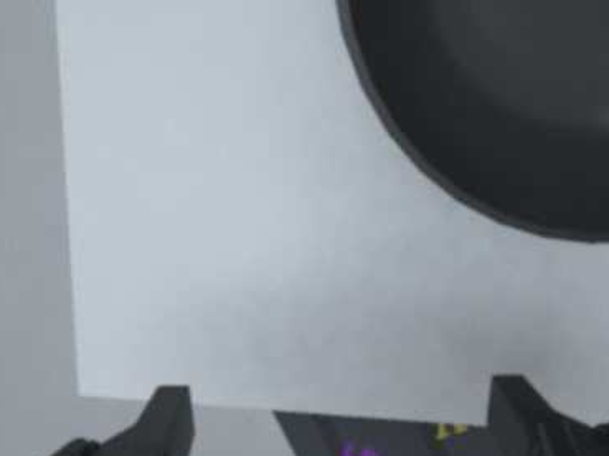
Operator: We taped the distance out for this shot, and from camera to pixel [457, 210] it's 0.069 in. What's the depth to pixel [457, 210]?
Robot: About 7.9 in, going by the photo. Is 0.069 in a typo?
